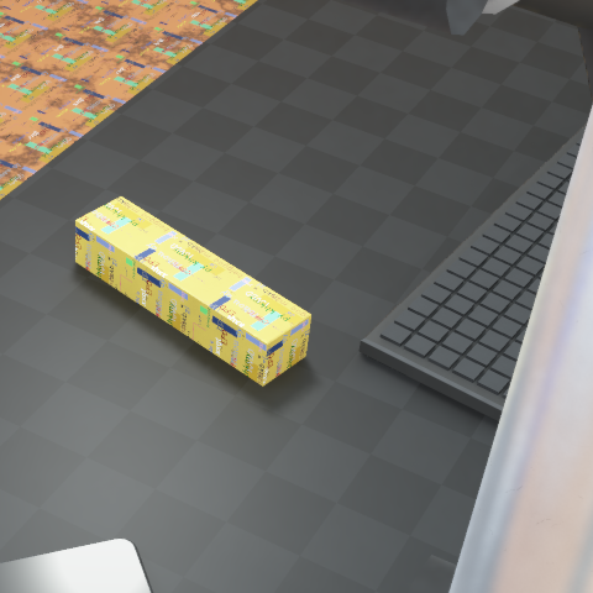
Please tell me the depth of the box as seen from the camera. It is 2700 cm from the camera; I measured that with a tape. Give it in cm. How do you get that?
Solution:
2700 cm can't be right, so I'll go by the picture.
Physical span: about 5.5 cm
Edge pixels: (168, 321), (213, 255)
Span in the image = sqrt((213 - 168)^2 + (321 - 255)^2) = 80 px
Focal length: about 1430 px
Distance = focal length * physical span / span in the image = 1430 * 5.5 / 80 = 98.3 cm
